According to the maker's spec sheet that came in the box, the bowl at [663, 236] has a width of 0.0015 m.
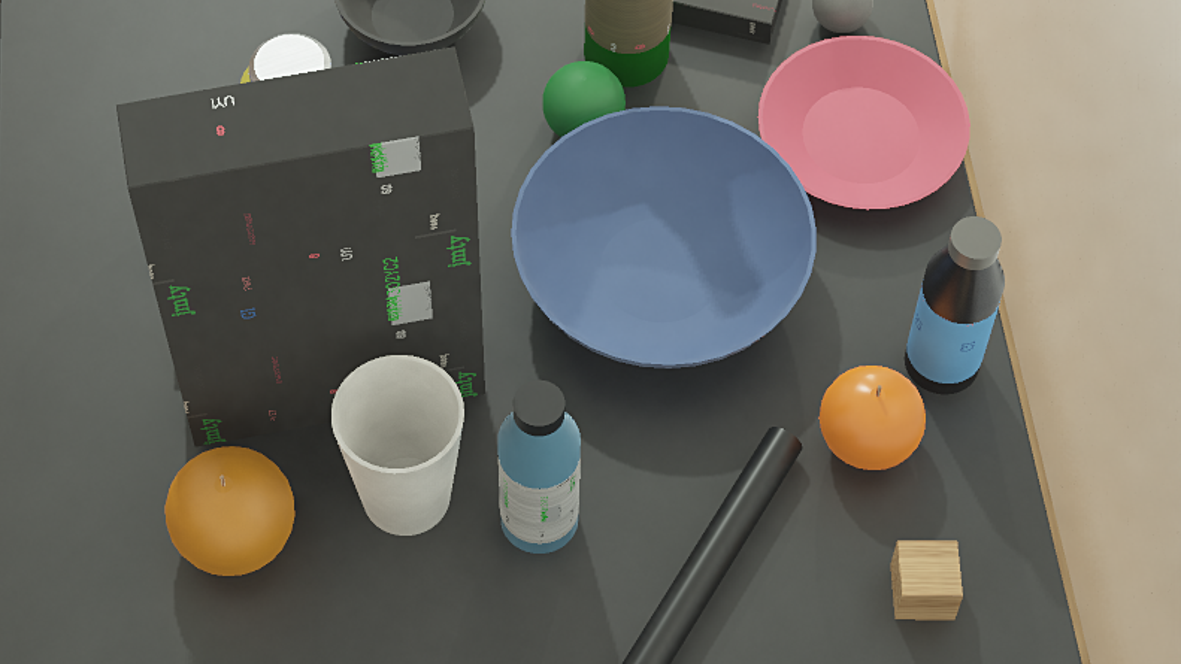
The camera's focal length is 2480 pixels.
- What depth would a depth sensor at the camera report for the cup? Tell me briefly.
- Close to 1.55 m.
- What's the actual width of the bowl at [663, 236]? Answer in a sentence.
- Roughly 0.2 m. The 0.0015 m figure must have the wrong number or unit.
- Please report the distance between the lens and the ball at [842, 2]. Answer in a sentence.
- The depth is 1.72 m.
